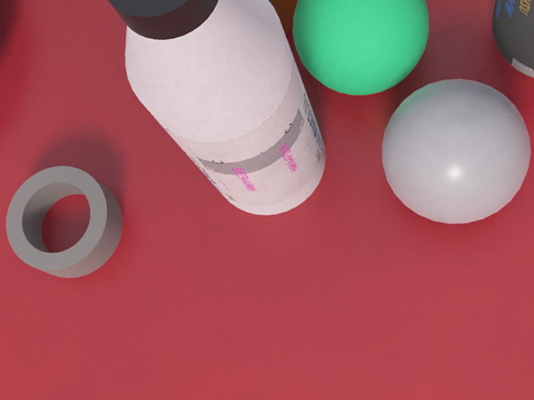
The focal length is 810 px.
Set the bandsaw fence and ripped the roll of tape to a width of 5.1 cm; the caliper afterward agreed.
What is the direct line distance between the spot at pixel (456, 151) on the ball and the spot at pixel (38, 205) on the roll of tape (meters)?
0.19m
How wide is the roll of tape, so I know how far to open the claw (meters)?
0.051m
